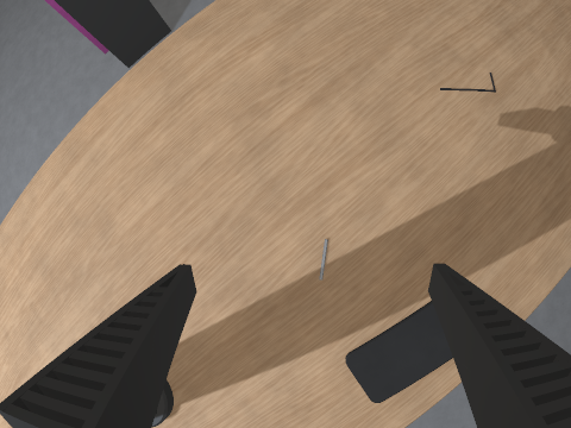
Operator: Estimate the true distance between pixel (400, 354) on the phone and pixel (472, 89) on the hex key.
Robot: Approximately 32.3 cm.
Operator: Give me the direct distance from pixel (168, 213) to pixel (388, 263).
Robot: It's about 25.9 cm.
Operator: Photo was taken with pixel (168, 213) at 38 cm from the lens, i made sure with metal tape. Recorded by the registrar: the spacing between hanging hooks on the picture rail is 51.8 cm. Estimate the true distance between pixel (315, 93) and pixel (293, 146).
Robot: 6.8 cm
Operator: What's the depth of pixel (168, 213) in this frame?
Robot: It's 38 cm away.
